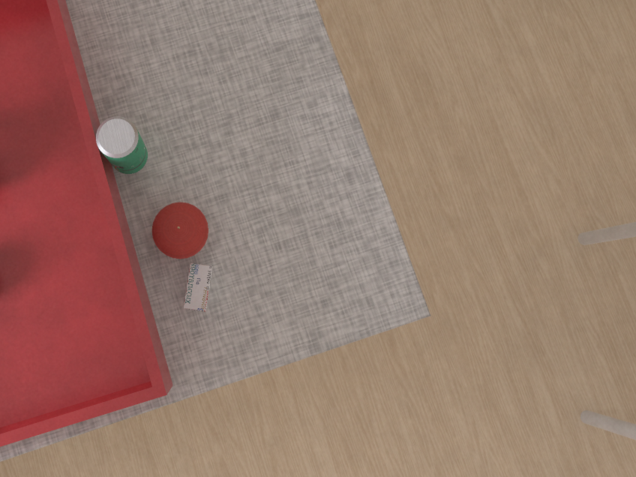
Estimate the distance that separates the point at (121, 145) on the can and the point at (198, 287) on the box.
Estimated: 224 millimetres.
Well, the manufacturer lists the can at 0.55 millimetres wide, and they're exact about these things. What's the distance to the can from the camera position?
It's roughly 1001 millimetres from the lens.
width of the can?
About 49 millimetres, going by the photo. Is 0.55 millimetres a typo?
